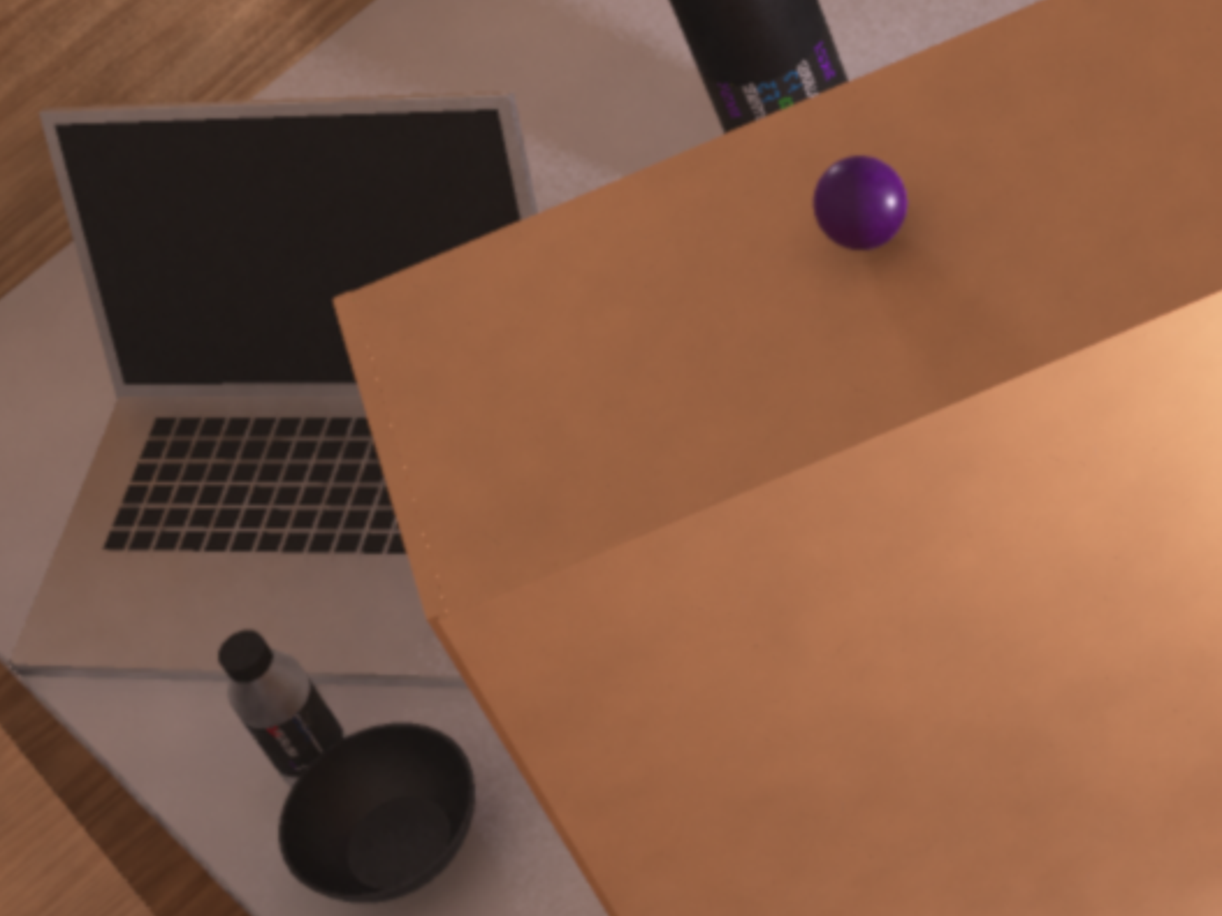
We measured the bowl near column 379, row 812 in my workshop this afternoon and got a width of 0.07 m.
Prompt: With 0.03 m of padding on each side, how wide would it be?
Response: It works out to 0.13 m.

